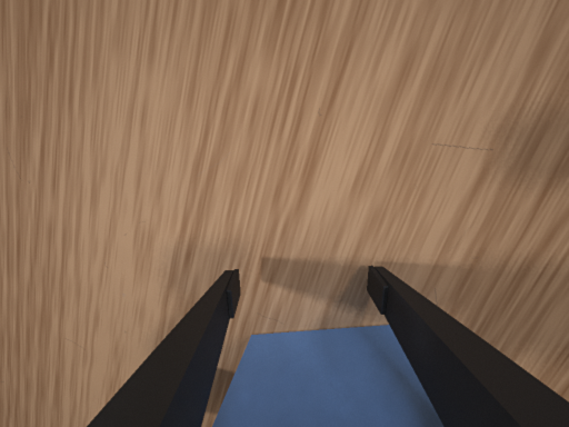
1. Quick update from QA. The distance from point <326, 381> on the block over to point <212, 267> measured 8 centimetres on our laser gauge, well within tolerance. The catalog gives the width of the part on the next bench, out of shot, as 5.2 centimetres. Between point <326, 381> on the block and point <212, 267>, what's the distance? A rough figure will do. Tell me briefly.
Straight line: 8 centimetres.
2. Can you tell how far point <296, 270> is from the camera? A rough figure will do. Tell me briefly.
13 centimetres.
